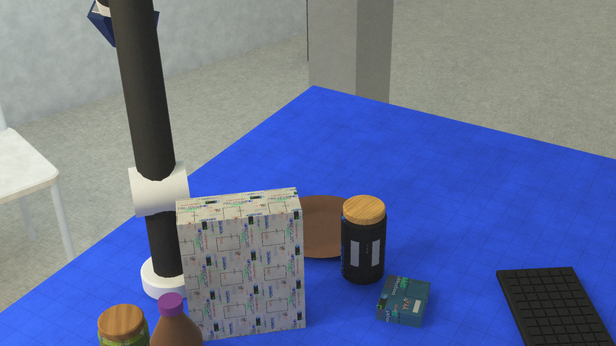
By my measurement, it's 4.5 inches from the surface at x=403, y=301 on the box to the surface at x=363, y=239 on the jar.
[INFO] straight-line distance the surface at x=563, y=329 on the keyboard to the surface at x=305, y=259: 17.3 inches
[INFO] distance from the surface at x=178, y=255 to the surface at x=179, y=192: 5 inches
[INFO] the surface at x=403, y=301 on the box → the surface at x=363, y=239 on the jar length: 4.5 inches
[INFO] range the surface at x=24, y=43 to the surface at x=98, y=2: 92.5 inches
